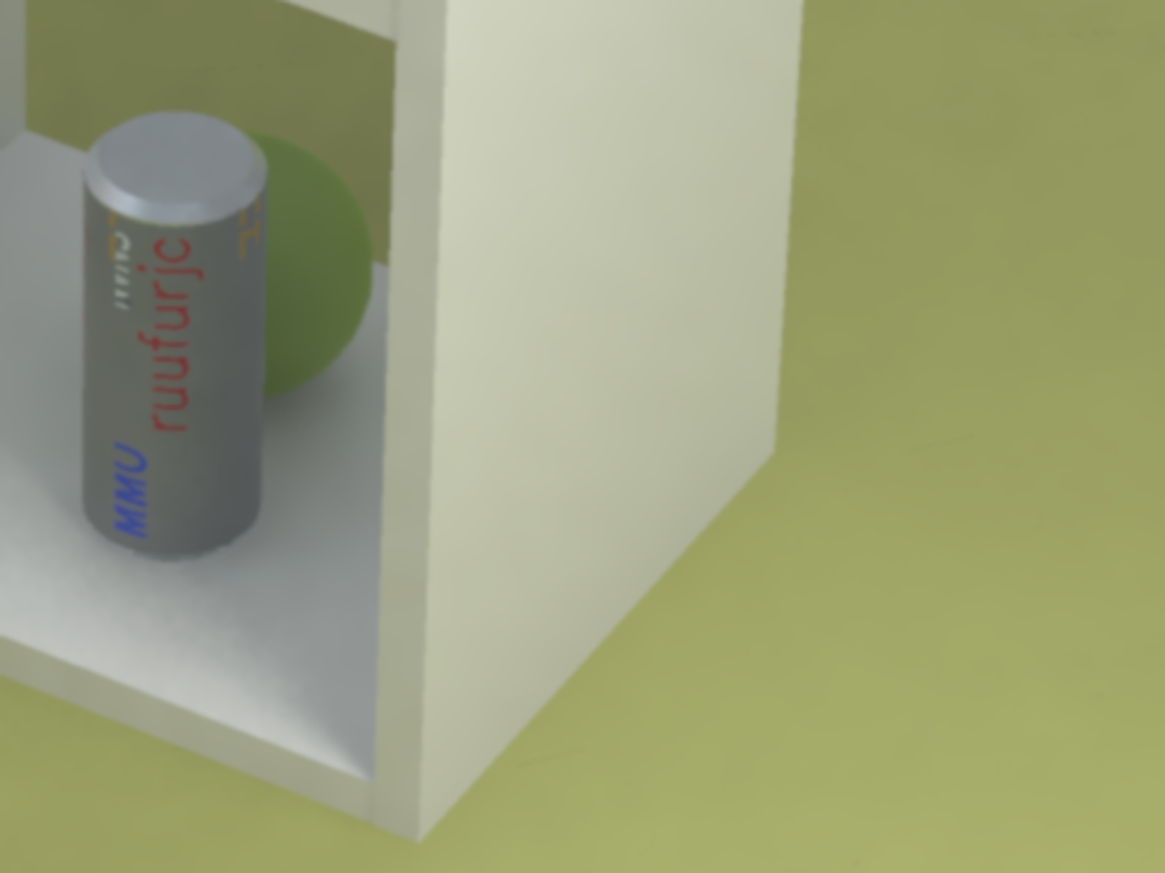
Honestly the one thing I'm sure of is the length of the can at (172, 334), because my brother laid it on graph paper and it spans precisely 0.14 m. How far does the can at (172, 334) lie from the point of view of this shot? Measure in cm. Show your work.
Real span = 14.0 cm, as given
Endpoints: (174, 112), (174, 558)
Apparent span = 558 − 112 = 446 px
Focal length ≈ 8630 px
Depth = focal length × real span ÷ apparent span = 8630 × 14.0 ÷ 446 = 270.9 cm
